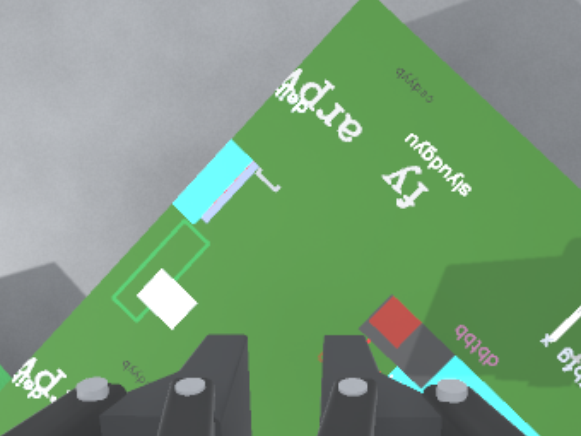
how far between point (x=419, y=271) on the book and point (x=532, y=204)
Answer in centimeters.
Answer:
3 centimetres
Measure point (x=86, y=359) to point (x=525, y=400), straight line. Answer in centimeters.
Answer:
10.6 centimetres
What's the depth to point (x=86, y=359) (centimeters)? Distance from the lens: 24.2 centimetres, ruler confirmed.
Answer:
24.2 centimetres
